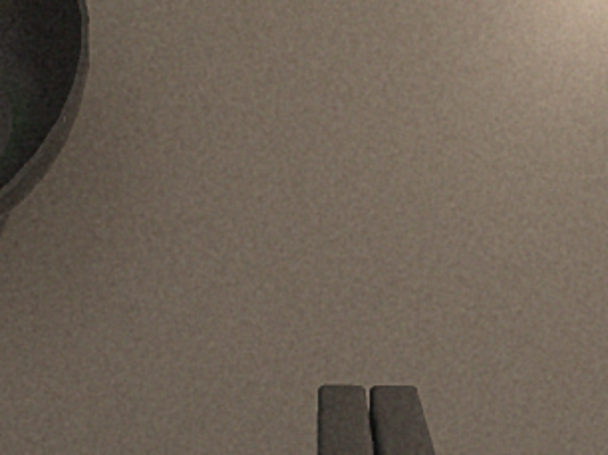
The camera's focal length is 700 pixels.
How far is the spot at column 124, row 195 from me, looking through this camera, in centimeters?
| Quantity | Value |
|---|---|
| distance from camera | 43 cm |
43 cm.
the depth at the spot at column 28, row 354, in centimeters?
39.2 cm.
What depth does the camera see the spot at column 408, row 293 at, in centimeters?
39.6 cm.
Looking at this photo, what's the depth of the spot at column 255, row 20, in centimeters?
47.9 cm.
